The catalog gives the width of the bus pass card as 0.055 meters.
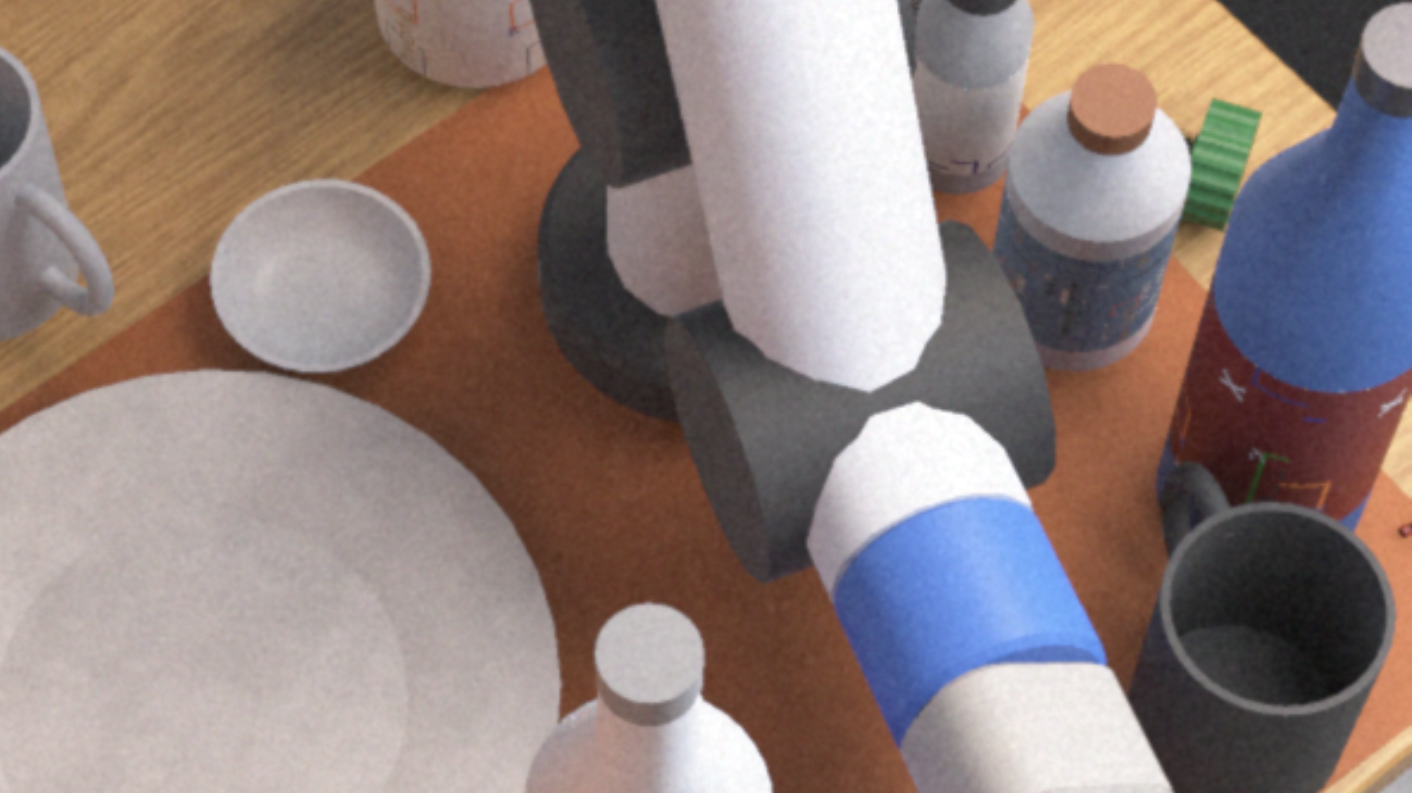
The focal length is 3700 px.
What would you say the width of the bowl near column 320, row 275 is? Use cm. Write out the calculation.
Distance ≈ 141.1 cm
Opposite edges: (213, 275), (429, 275)
Span in the image = 429 - 213 = 216 px
True span = distance · span in the image / focal length = 141.1 · 216 / 3700 = 8.2 cm
